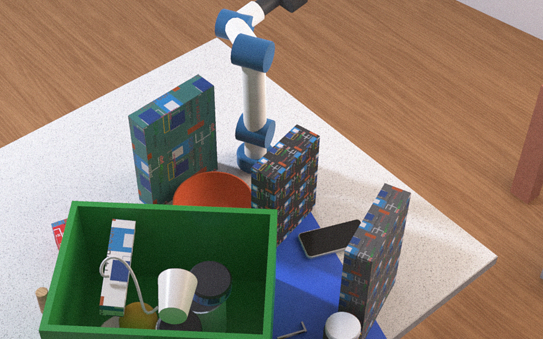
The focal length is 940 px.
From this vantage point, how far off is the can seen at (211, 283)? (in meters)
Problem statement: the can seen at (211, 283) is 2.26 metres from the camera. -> 2.26
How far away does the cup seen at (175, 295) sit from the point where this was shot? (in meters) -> 2.14
